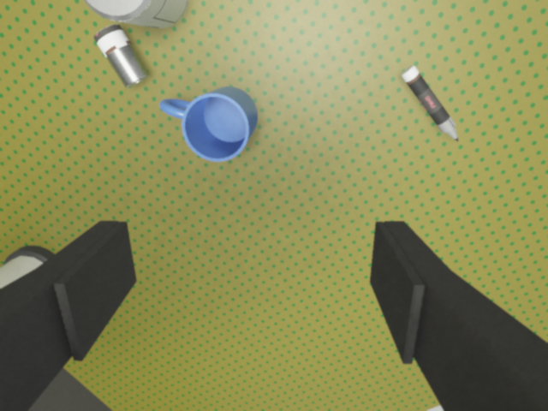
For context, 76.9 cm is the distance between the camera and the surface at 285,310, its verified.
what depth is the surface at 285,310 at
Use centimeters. 76.9 cm.
